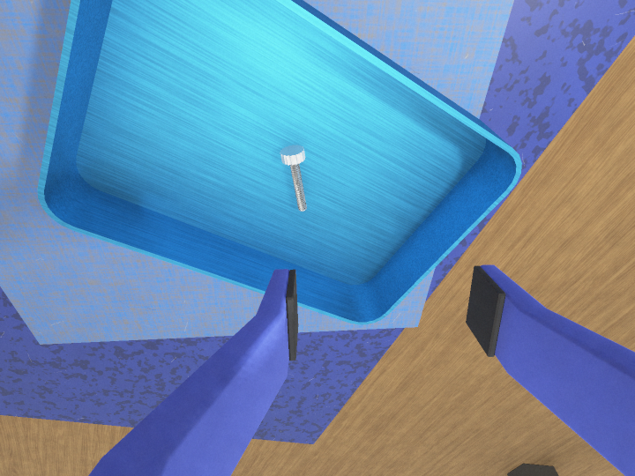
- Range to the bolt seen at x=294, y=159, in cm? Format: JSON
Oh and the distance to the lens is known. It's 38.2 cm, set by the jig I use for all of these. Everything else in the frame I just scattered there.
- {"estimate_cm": 38.2}
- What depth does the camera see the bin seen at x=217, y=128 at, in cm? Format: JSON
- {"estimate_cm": 38.1}
